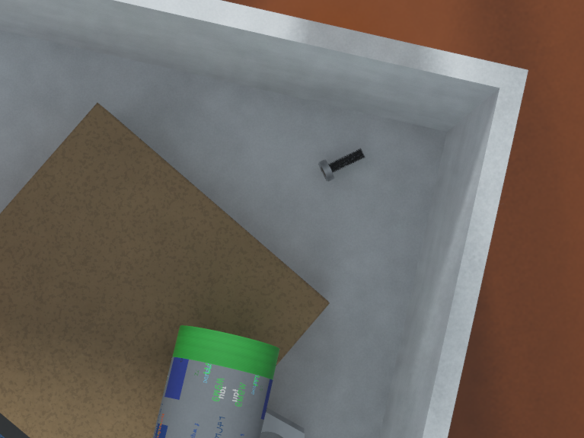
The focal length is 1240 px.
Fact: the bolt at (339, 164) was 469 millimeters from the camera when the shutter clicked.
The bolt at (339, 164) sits 469 millimeters from the camera.
